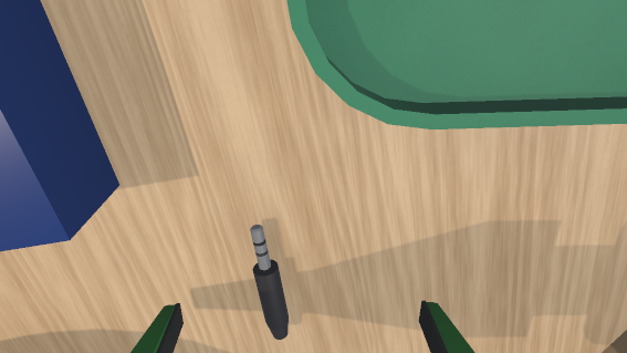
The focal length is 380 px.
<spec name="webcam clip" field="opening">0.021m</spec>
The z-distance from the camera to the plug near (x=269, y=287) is 0.108m.
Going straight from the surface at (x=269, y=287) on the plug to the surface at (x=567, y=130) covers 0.089m.
